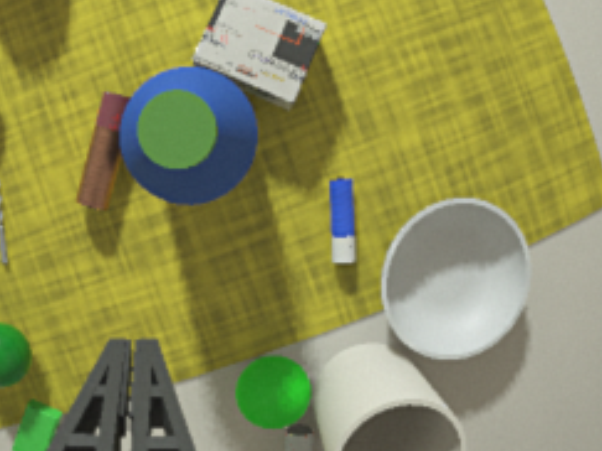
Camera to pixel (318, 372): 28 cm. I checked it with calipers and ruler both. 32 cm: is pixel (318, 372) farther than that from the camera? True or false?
false
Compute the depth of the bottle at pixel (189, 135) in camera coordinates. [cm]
16 cm
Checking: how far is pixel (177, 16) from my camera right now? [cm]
25.7 cm
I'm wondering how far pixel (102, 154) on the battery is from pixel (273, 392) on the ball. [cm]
12.6 cm
